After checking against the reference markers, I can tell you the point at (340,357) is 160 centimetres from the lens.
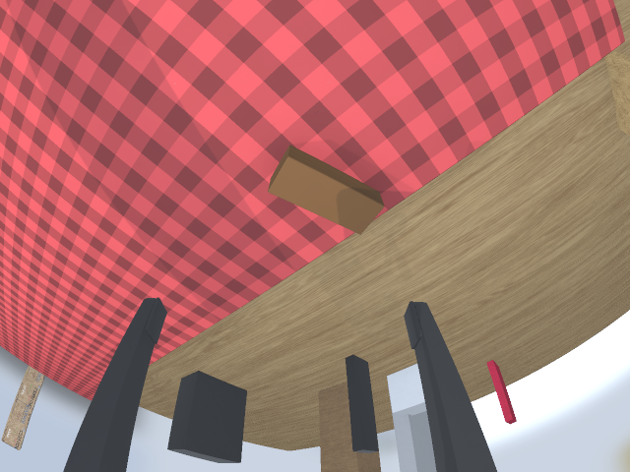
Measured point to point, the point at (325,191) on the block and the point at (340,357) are 161 centimetres apart.
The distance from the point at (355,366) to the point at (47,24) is 169 centimetres.
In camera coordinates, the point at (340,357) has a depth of 160 centimetres.
